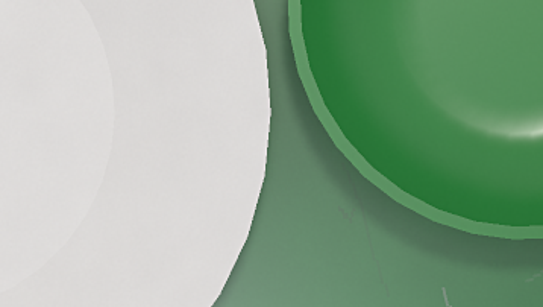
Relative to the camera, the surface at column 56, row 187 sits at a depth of 0.73 m.
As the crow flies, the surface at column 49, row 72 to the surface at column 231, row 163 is 0.05 m.
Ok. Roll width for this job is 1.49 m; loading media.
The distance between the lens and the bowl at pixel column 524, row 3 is 0.73 m.
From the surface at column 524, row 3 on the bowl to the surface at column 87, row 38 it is 0.11 m.
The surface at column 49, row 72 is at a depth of 0.73 m.
